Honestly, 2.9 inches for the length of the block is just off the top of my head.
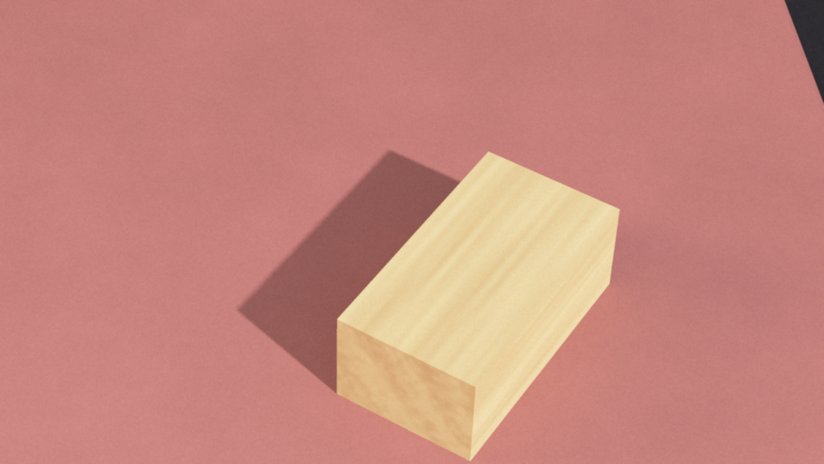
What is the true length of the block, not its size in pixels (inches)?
2.8 inches
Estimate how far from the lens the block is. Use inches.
18 inches
